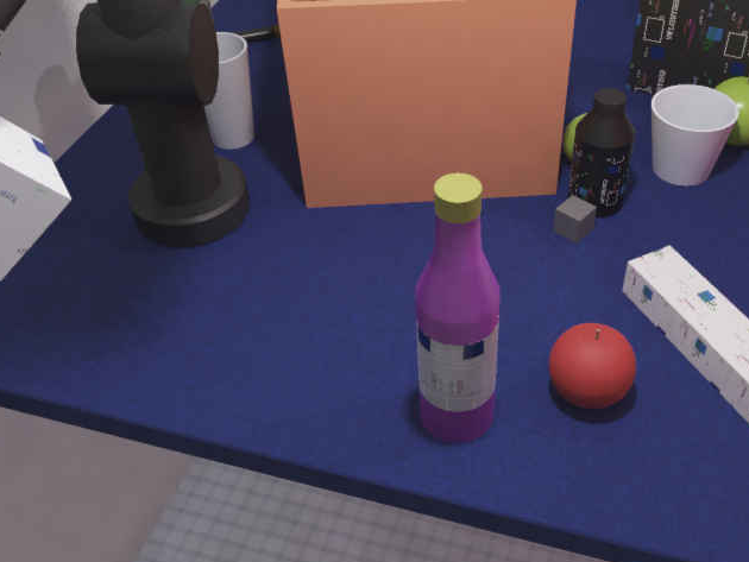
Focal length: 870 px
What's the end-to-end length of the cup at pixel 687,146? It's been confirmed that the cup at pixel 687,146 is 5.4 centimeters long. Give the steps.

Real size = 5.4 cm (given)
No estimate is needed, so the answer is 5.4 cm.
